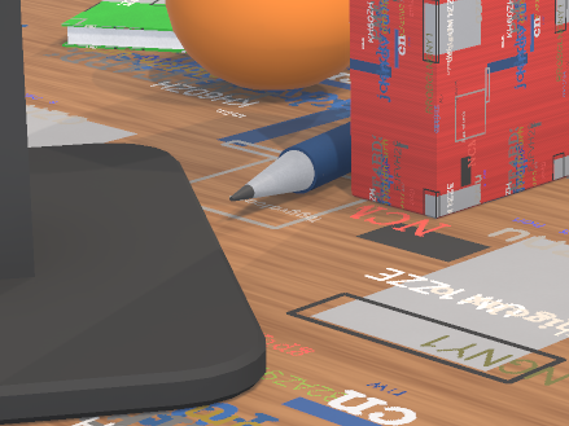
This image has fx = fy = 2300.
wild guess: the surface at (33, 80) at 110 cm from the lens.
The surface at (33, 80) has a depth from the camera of 89.2 cm.
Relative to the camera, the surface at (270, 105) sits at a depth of 84.8 cm.
